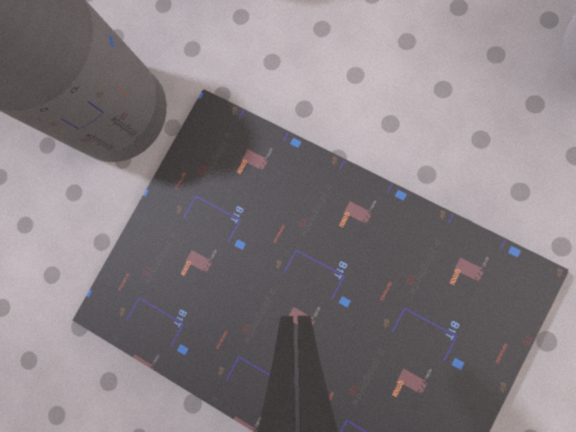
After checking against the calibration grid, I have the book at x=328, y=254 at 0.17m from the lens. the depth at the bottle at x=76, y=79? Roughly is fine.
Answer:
Depth: 0.14m.
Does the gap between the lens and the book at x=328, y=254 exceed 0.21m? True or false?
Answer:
False
